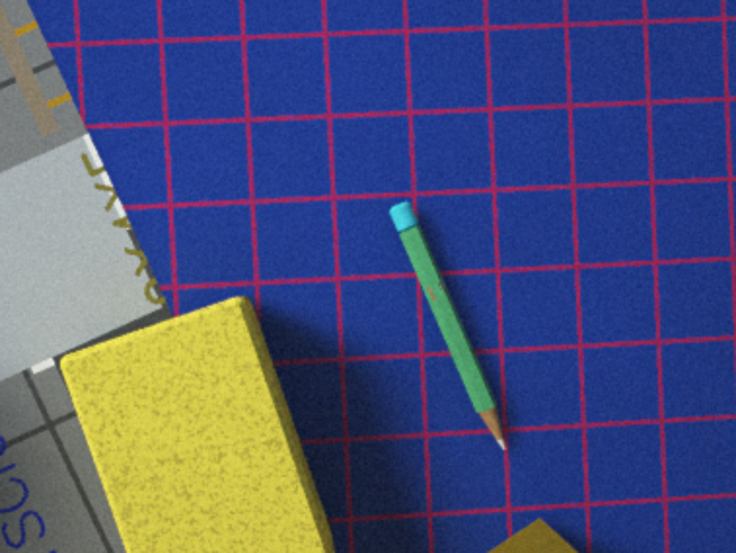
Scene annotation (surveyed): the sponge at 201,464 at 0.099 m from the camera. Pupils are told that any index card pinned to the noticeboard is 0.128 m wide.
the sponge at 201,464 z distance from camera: 0.099 m
